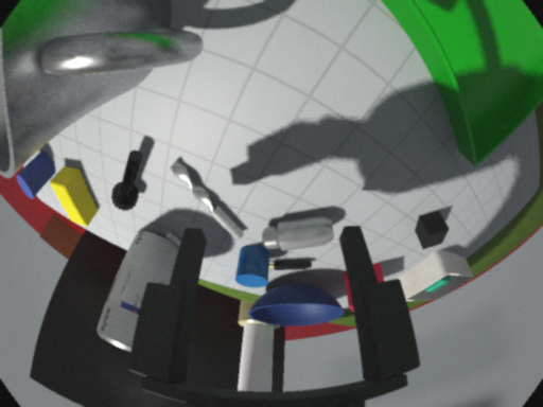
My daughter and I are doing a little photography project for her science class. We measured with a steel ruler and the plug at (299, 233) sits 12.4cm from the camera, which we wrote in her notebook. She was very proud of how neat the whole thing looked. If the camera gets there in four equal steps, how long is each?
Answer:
That would be 3.1cm.
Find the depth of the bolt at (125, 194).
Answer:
The depth is 11.2cm.
